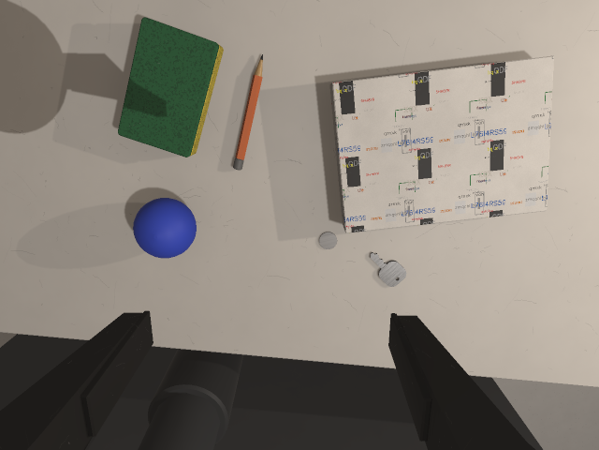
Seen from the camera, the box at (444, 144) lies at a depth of 0.368 m.
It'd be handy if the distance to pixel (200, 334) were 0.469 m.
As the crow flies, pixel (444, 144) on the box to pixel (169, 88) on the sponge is 0.244 m.
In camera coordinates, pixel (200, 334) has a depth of 0.455 m.
